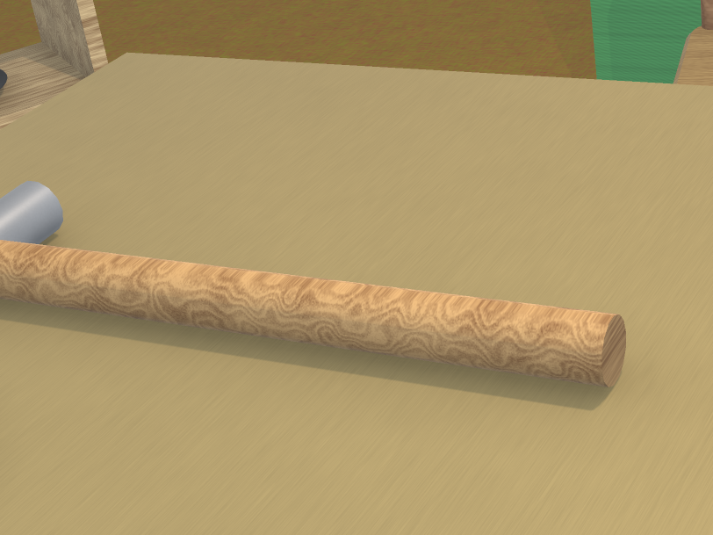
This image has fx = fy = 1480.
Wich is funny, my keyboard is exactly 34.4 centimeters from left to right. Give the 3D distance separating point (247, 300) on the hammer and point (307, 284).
2.5 centimeters
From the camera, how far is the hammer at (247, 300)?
55.7 centimeters
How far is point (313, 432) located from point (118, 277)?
12.2 centimeters
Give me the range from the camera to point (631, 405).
49.5 centimeters
